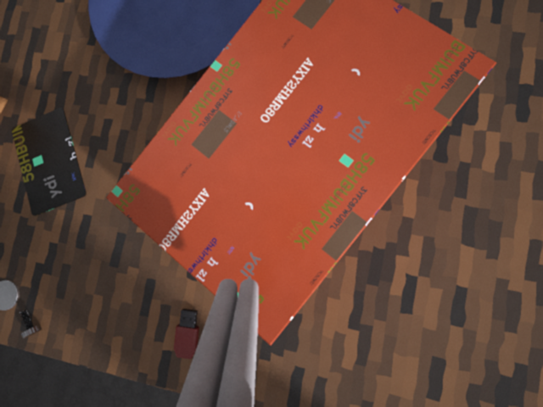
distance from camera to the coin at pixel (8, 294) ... 21.7 centimetres
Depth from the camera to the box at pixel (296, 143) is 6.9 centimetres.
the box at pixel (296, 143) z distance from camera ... 6.9 centimetres
